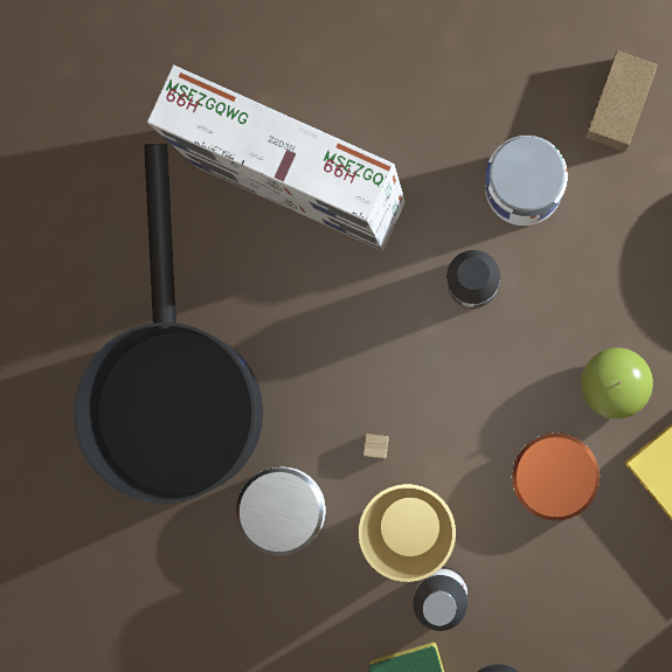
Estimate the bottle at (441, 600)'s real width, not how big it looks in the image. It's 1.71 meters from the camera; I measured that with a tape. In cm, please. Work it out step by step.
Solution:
Distance from the camera = 171.0 cm (your figure)
Edge pixels: (414, 598), (466, 598)
Apparent size = 466 − 414 = 52 px
Focal length ≈ 1860 px
True size = distance from the camera × apparent size / focal length = 171.0 × 52 / 1860 = 4.8 cm
